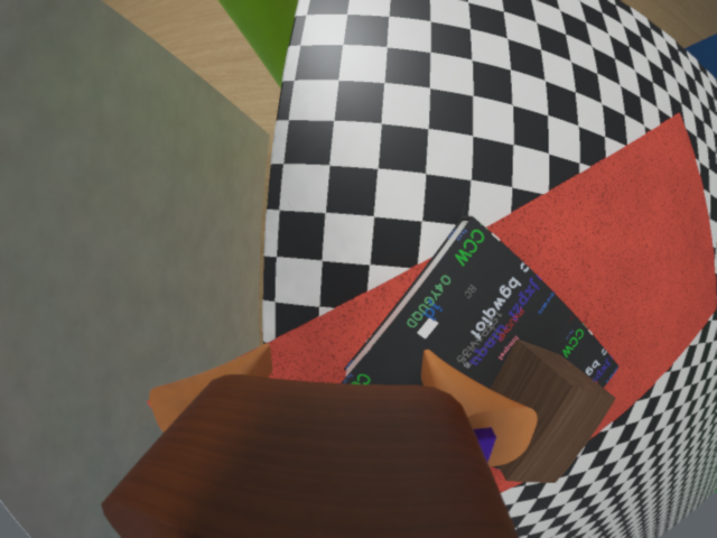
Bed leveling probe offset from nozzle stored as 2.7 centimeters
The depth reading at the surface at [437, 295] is 17.2 centimeters.
